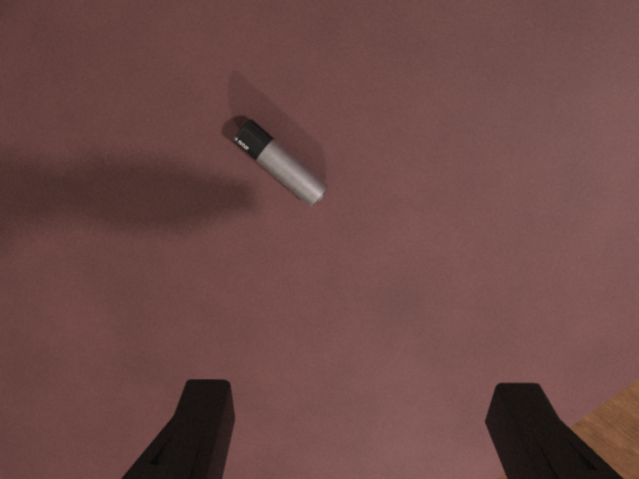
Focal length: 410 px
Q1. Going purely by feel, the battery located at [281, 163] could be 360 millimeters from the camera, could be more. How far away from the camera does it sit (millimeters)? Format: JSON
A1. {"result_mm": 196}

